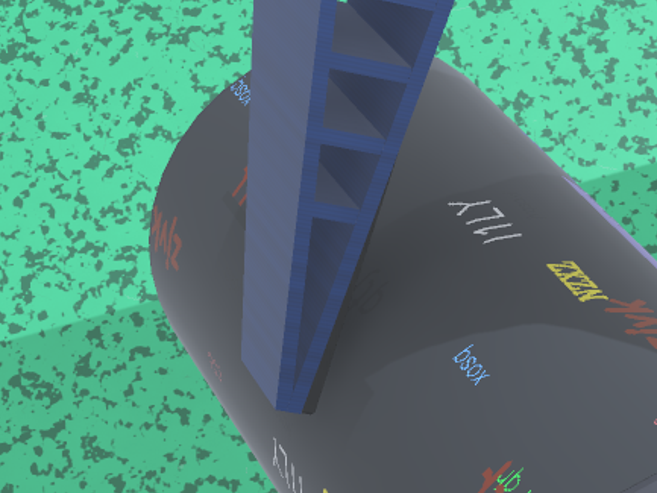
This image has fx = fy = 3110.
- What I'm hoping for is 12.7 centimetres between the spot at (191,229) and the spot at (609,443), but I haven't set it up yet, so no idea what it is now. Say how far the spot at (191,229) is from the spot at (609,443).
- About 10.3 centimetres apart.
